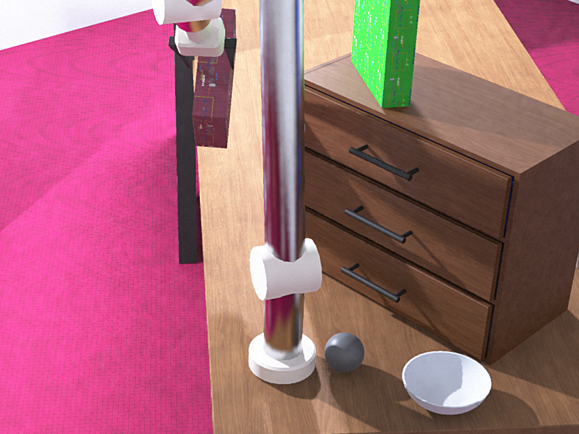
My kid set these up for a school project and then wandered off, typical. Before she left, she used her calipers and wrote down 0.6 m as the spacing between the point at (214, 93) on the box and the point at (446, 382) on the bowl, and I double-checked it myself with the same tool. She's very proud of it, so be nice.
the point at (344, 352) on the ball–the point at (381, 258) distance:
0.2 m.
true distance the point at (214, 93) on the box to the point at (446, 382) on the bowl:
0.6 m.
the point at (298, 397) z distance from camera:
1.8 m.
